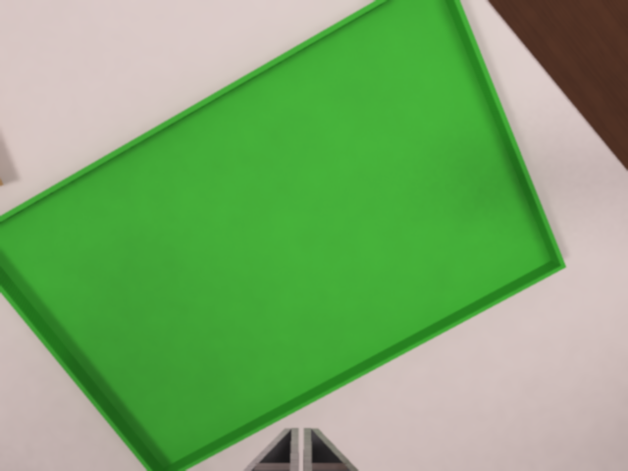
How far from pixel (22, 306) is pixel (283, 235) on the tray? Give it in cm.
14.8 centimetres
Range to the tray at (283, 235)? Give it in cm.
26.4 centimetres
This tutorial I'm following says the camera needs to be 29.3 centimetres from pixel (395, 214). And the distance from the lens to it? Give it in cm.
26.8 centimetres
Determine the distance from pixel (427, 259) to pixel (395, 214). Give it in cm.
3.5 centimetres
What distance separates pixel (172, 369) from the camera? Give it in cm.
28 centimetres
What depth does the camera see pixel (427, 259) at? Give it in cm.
27.7 centimetres
